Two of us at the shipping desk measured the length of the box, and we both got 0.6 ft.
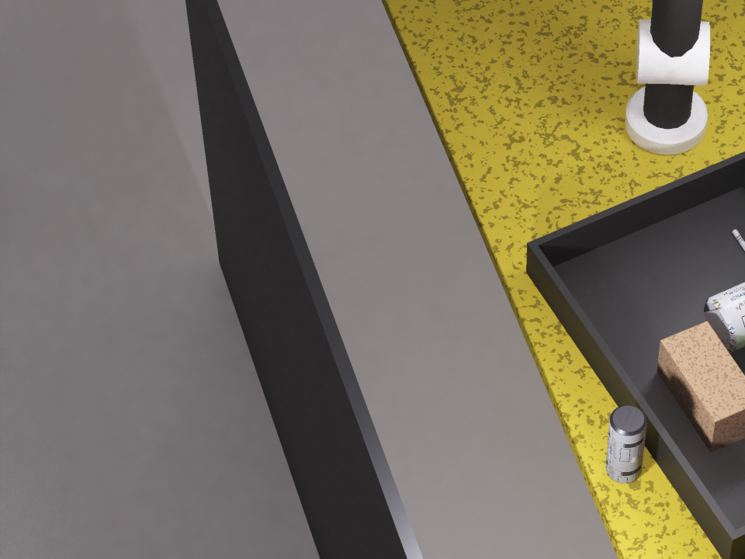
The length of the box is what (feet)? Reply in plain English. It's 0.6 ft long.
